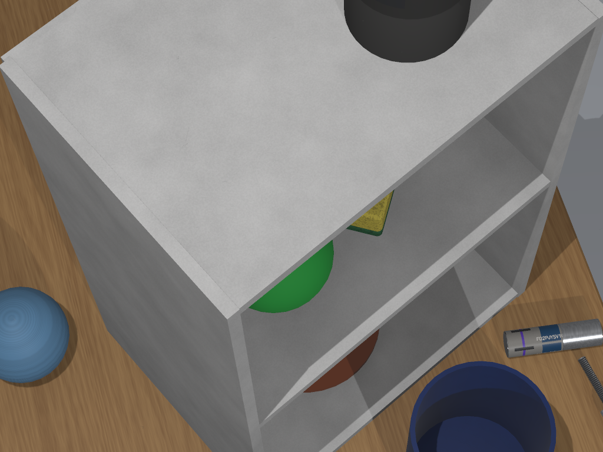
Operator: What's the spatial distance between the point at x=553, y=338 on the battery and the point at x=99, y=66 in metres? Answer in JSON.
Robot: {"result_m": 0.442}
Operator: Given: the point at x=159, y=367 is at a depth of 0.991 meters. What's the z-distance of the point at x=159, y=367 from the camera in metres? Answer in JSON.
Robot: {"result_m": 0.991}
